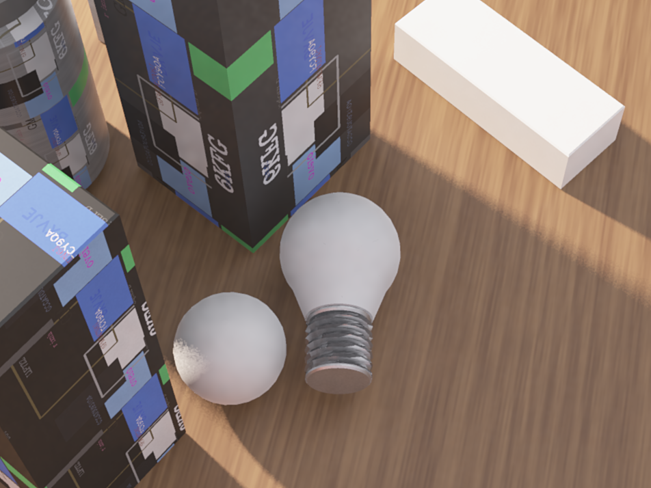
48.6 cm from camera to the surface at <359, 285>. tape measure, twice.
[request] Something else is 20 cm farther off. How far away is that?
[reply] 68.6 cm.
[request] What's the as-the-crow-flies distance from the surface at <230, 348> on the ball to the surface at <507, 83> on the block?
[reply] ~17.3 cm.
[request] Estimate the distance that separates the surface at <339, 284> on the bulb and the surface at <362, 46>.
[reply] ~9.5 cm.
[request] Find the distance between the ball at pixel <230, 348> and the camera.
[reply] ~47.1 cm.
